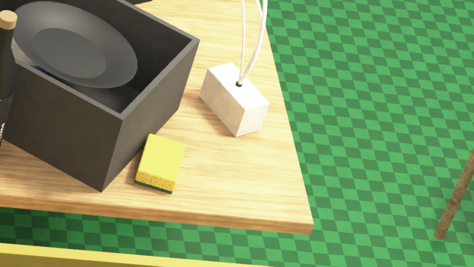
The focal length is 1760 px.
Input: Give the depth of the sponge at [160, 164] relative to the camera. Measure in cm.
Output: 312 cm
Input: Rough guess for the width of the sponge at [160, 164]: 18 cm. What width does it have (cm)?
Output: 7 cm
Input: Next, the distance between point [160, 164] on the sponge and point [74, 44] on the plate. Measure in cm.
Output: 27 cm
